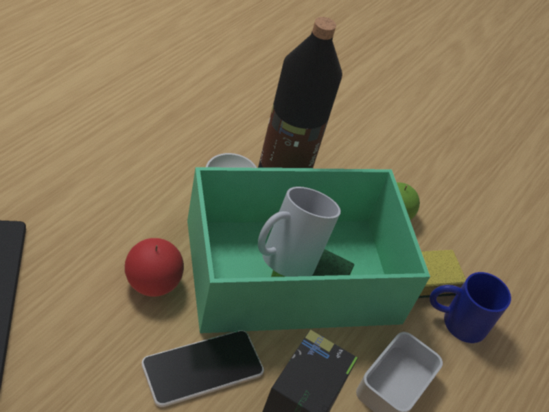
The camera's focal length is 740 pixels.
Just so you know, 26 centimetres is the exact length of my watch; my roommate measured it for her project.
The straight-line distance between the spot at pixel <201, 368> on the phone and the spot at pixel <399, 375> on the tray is 27 centimetres.
